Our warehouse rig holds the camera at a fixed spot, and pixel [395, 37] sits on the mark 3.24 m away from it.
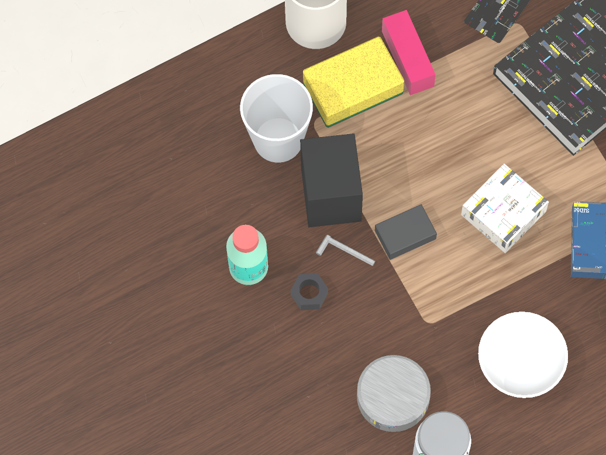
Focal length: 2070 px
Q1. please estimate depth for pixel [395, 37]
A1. 3.24 m

